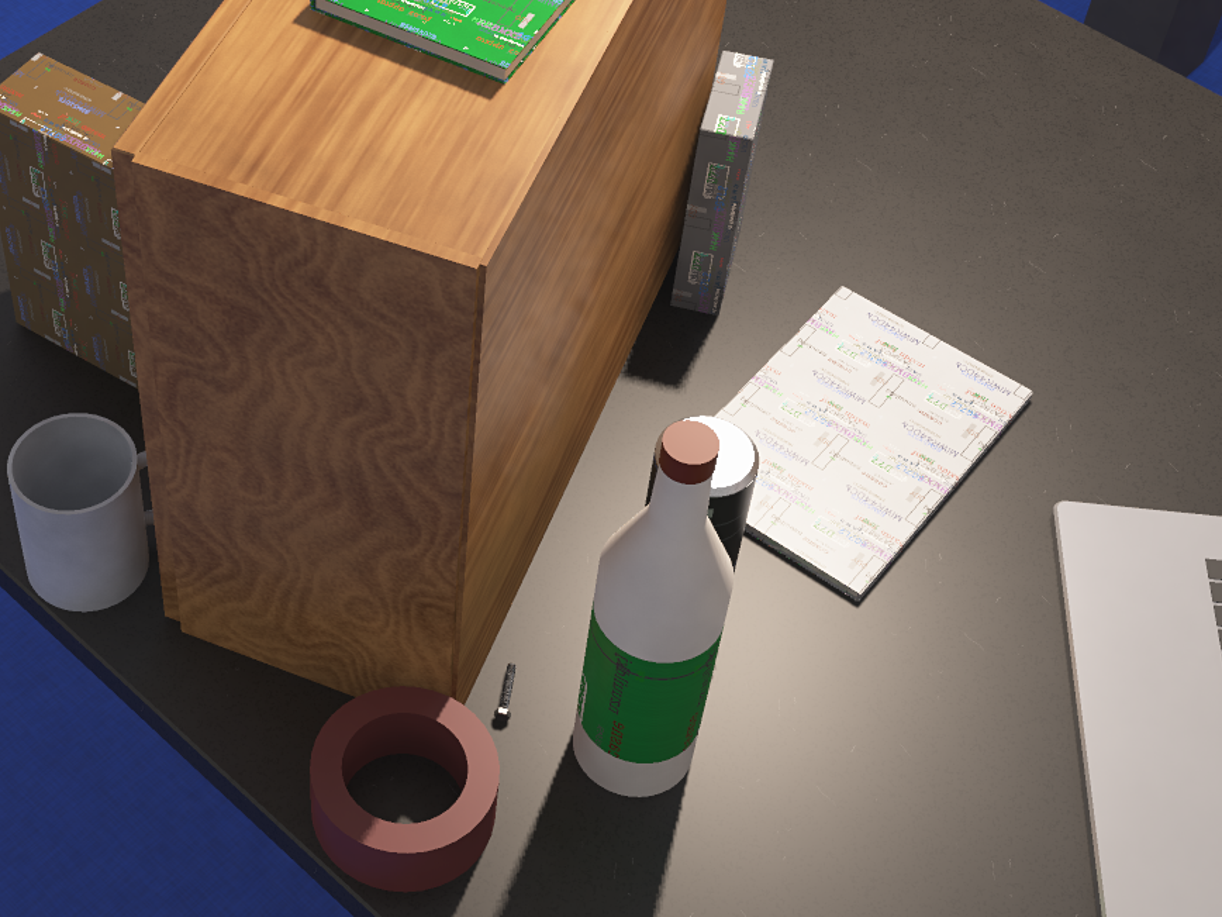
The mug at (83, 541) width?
0.08 metres

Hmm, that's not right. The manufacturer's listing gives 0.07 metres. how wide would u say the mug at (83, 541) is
0.07 metres

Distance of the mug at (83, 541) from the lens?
1.16 metres

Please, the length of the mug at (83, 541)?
0.11 metres

